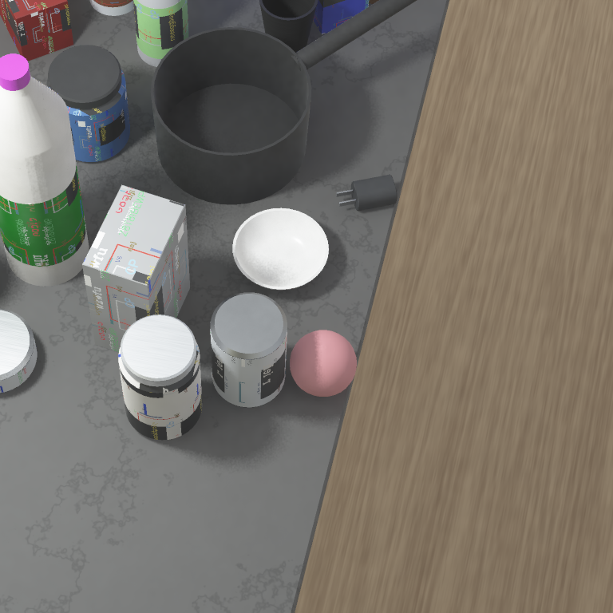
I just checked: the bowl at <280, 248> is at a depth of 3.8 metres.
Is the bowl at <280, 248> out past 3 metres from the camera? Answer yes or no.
yes
